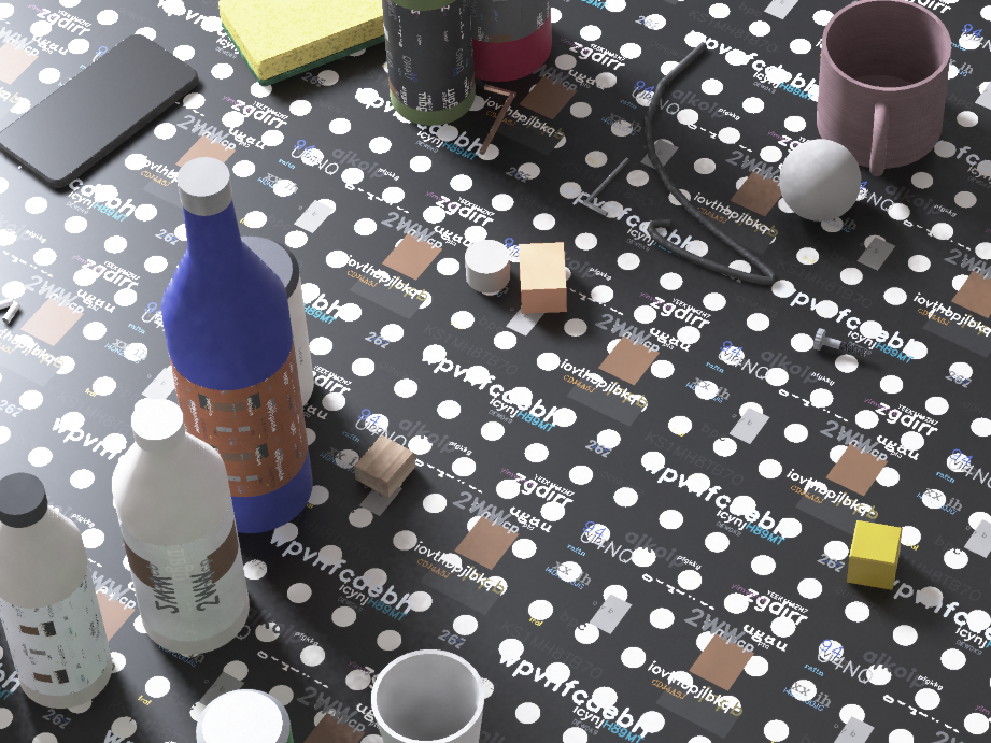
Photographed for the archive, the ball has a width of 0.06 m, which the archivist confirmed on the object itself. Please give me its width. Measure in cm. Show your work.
True size = 6.0 cm (given)
So the width is 6.0 cm.
